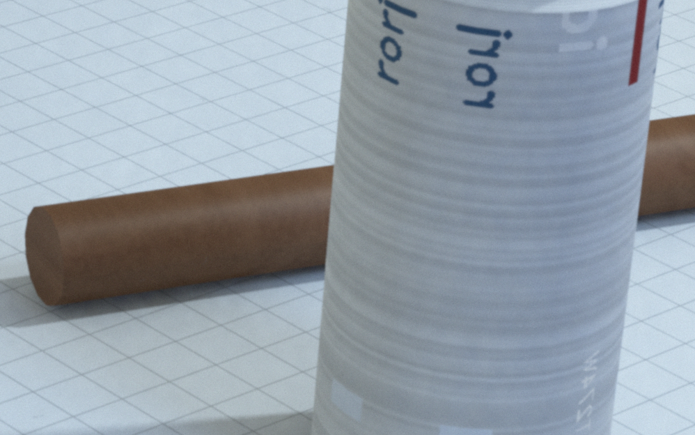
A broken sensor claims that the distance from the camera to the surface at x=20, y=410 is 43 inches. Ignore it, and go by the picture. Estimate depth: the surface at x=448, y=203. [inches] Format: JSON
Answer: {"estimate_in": 29.7}
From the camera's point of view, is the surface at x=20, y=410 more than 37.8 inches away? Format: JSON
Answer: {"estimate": false}
